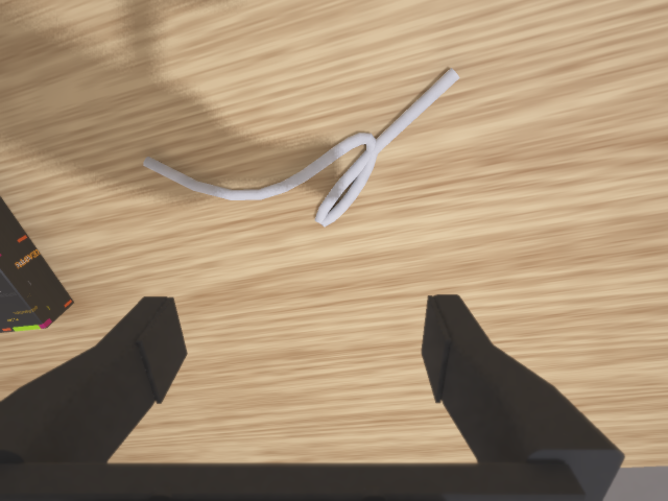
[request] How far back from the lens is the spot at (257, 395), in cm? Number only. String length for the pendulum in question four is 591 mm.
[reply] 33
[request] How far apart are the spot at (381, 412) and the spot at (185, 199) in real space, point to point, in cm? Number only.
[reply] 24.2
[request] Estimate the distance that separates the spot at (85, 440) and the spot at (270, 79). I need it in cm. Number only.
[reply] 17.5
